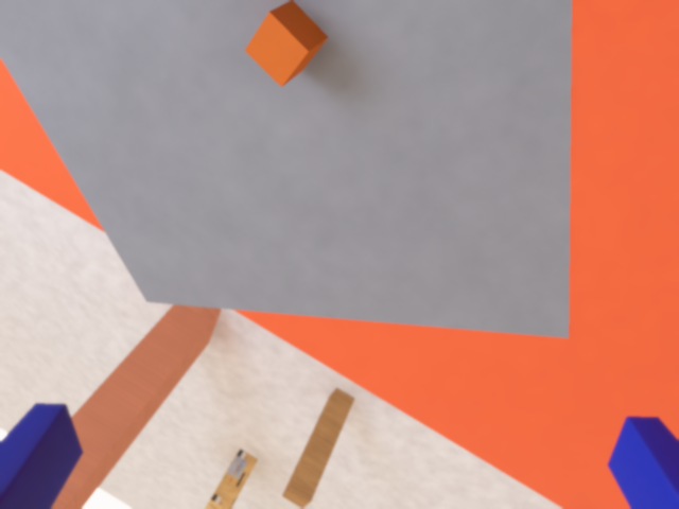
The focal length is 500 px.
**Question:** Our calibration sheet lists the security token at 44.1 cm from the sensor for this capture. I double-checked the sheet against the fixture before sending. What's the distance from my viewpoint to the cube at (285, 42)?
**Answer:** 30.8 cm

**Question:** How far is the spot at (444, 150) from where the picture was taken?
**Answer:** 34.7 cm

